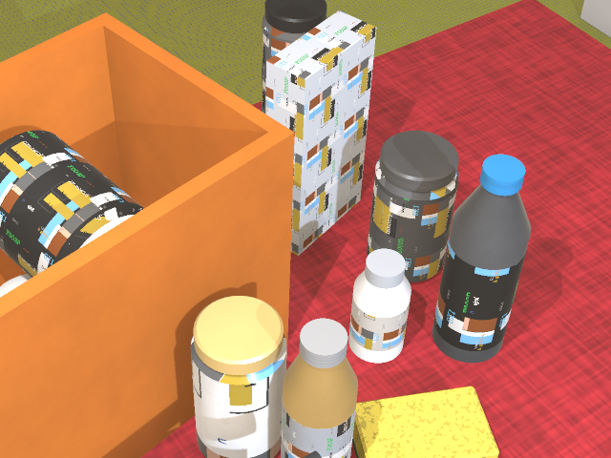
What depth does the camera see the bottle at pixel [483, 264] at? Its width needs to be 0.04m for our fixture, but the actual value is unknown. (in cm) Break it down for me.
Actual span ≈ 5.6 cm
Opposite edges: (447, 249), (521, 267)
Span in pixels = sqrt((521 - 447)^2 + (267 - 249)^2) = 76 px
Focal length ≈ 1040 px
Distance from the camera = focal length * actual span / span in pixels = 1040 * 5.6 / 76 = 76.6 cm
